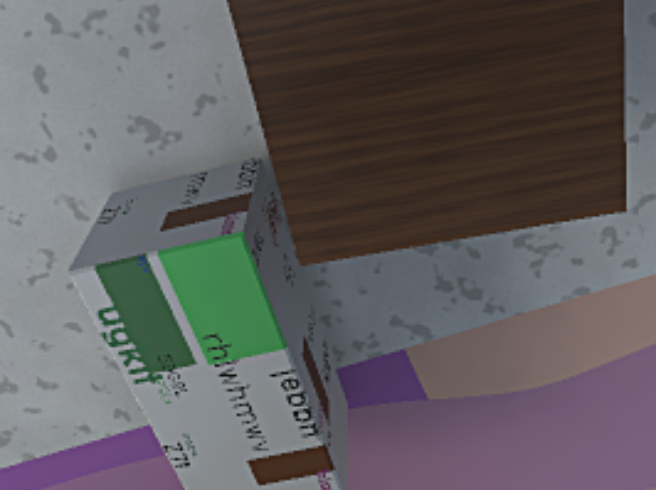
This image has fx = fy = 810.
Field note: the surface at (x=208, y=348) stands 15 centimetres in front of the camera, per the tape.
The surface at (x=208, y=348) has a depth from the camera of 15 centimetres.
